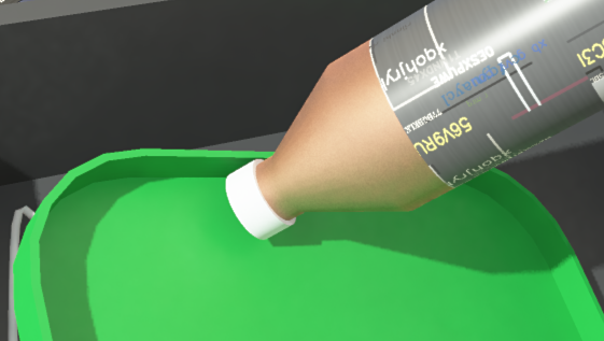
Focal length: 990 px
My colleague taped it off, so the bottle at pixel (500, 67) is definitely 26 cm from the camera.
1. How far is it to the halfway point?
13 cm.
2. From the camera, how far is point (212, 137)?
40.6 cm.
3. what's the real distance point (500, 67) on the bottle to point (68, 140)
18.5 cm.
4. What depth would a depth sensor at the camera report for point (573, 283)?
37.3 cm.
